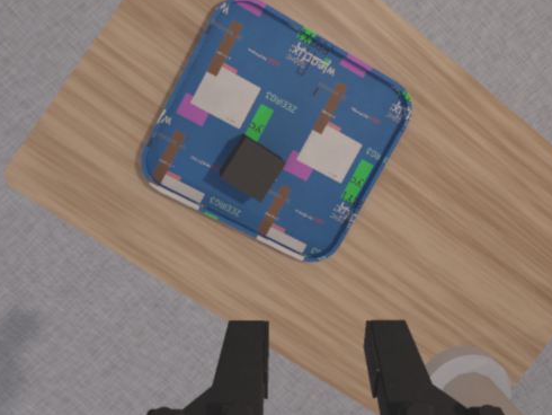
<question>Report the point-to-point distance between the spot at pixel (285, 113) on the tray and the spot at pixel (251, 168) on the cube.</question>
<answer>62 millimeters</answer>
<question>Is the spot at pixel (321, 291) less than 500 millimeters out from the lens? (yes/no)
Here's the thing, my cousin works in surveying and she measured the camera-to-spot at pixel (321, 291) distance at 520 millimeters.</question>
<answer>no</answer>
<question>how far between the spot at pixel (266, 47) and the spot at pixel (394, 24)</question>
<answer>115 millimeters</answer>
